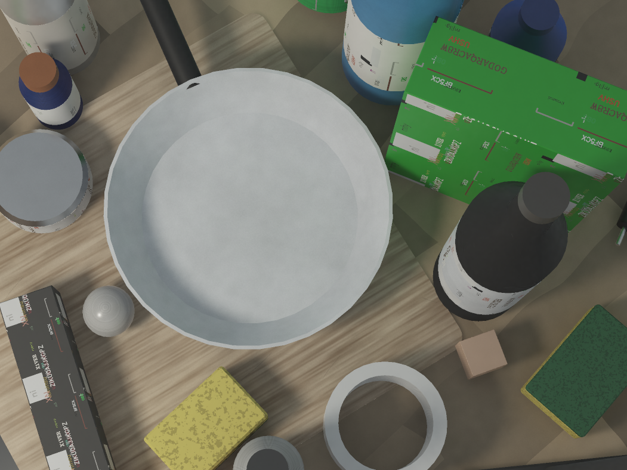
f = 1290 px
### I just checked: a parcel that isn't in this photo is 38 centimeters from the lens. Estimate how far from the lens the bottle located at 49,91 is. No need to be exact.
105 centimeters

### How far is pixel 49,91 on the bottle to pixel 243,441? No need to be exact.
33 centimeters

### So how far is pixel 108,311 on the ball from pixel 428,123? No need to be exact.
31 centimeters

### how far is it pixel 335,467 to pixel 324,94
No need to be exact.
31 centimeters

